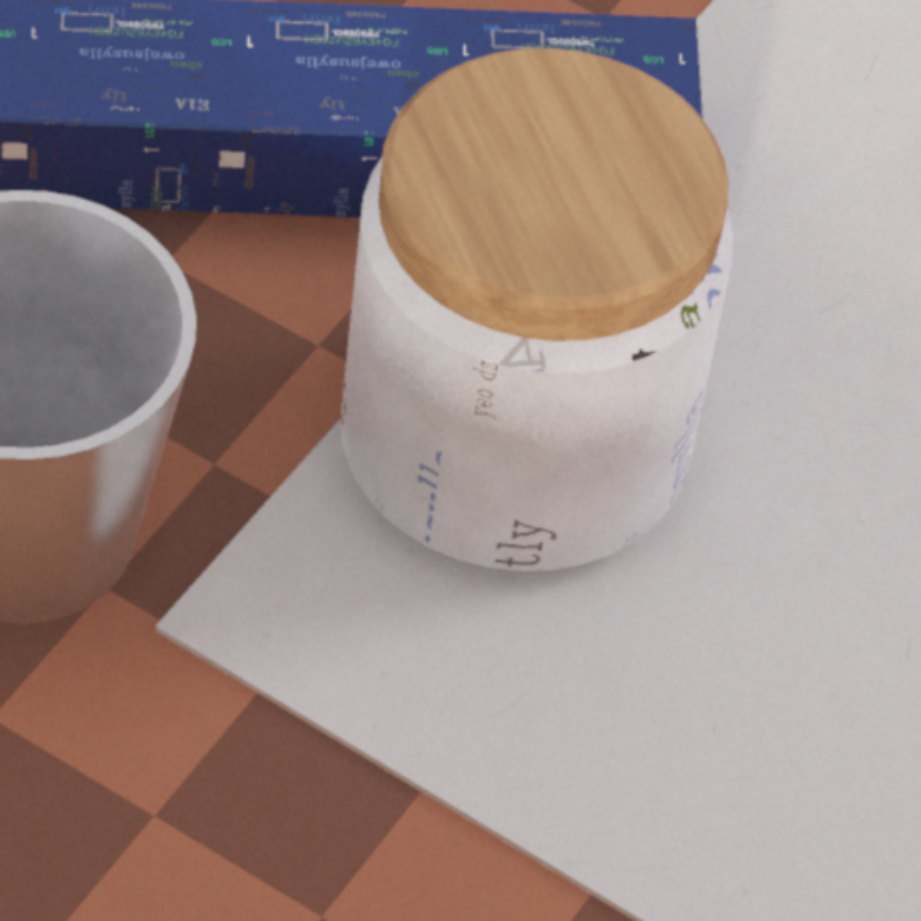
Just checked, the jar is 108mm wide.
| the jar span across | 108mm |
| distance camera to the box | 1409mm |
